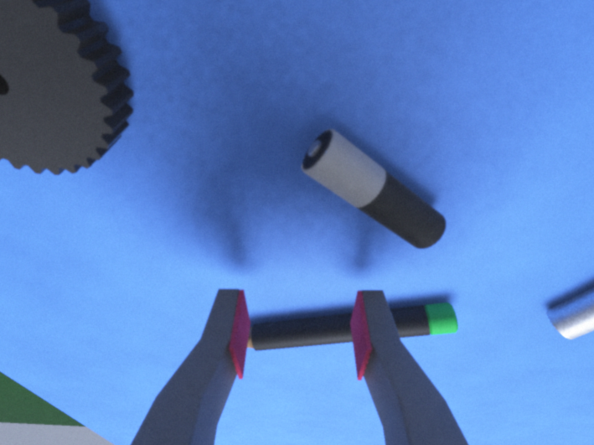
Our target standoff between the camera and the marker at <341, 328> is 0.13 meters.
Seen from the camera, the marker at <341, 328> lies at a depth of 0.149 meters.
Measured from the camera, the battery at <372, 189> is 0.088 meters away.
